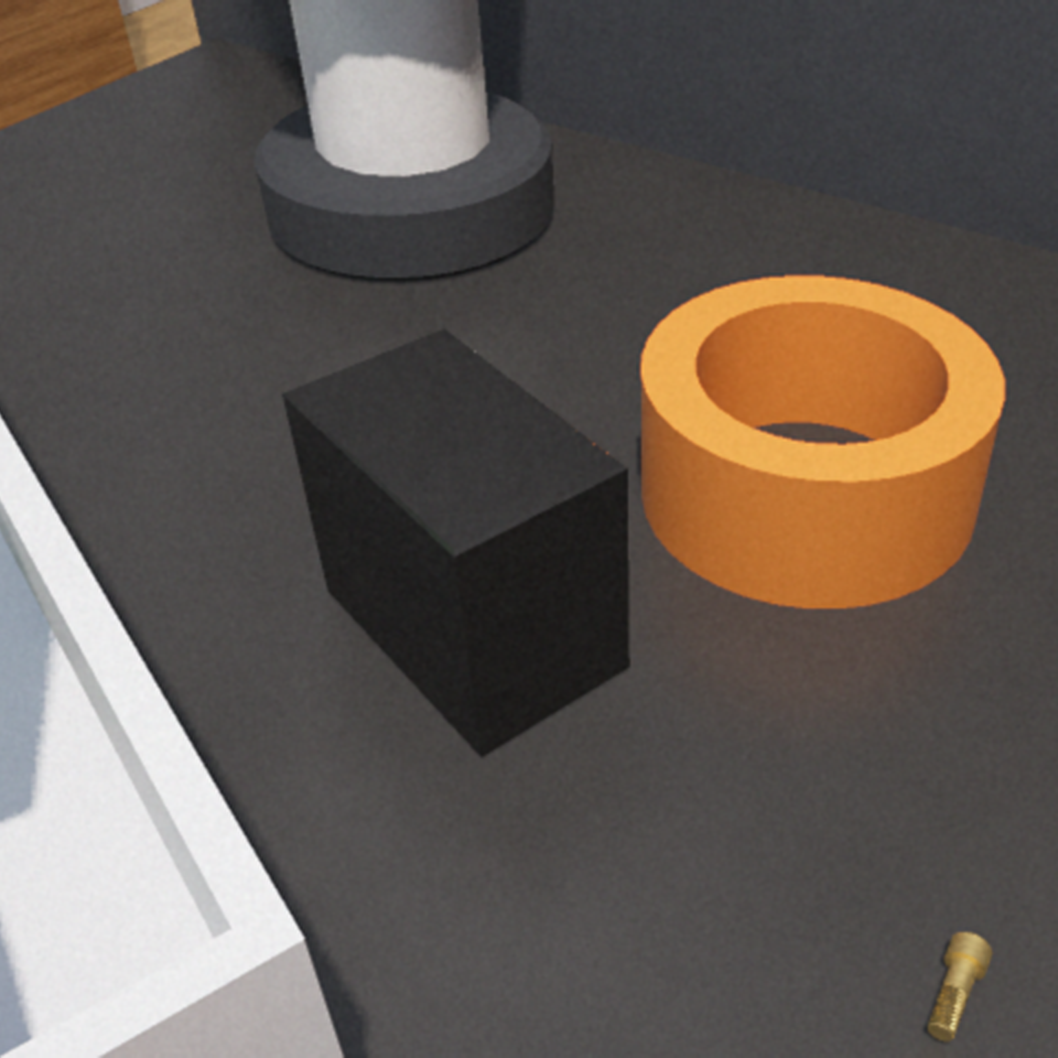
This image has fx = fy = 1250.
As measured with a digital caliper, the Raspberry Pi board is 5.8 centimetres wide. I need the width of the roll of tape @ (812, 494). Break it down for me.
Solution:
Distance ≈ 36.3 cm
Opposite edges: (642, 441), (992, 441)
Span in the image = 992 − 642 = 350 px
Actual span = distance × span in the image ÷ focal length = 36.3 × 350 ÷ 1250 = 10.2 cm
